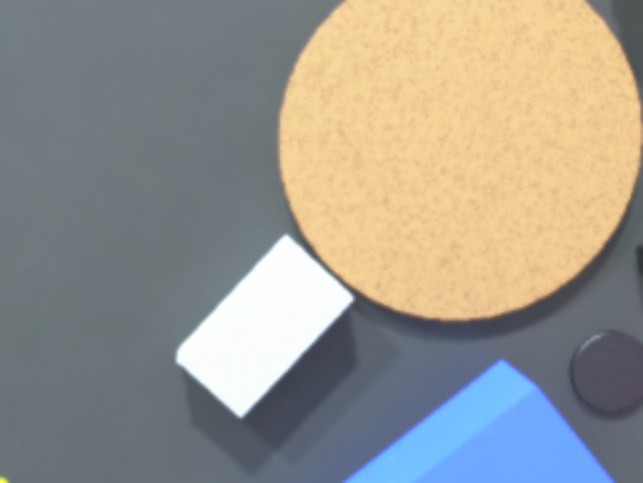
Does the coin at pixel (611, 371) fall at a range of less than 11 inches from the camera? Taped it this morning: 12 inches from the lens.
No.
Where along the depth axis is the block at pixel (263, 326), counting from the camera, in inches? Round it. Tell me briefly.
The camera is 11 inches from the block at pixel (263, 326).
